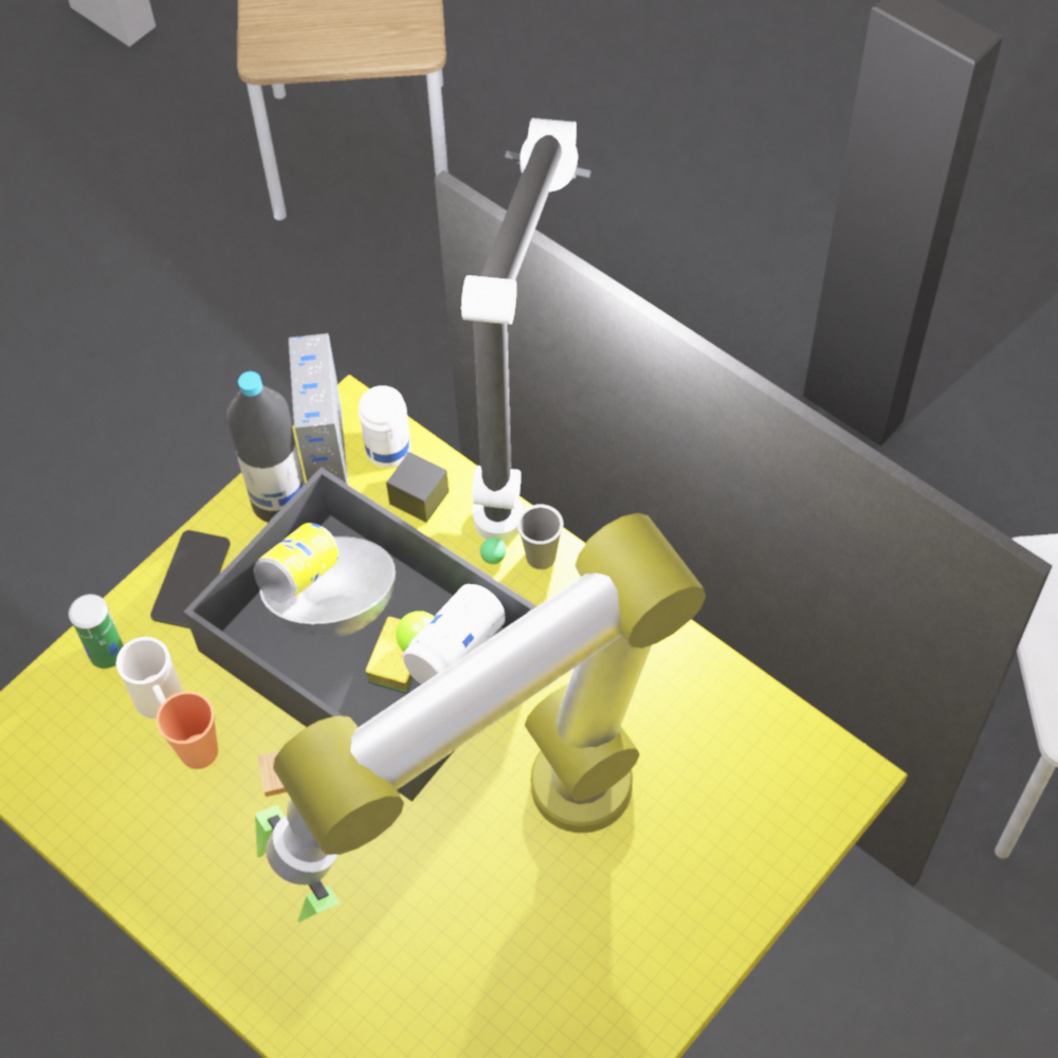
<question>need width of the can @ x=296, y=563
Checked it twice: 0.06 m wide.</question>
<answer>0.06 m.</answer>
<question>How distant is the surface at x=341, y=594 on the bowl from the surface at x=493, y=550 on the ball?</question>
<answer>Approx. 0.2 m.</answer>
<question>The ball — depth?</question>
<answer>Approx. 2.35 m.</answer>
